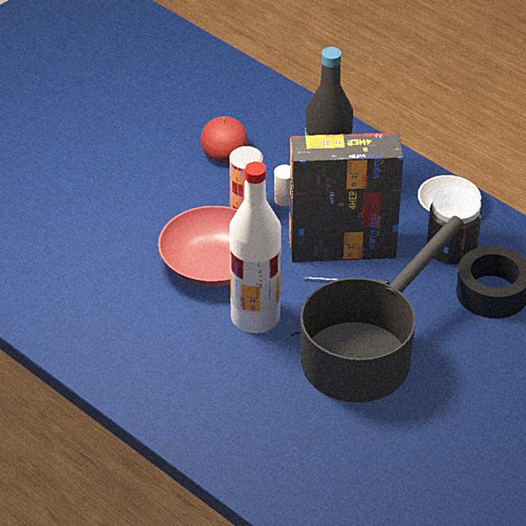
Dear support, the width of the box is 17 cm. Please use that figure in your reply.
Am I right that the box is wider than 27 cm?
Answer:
No.
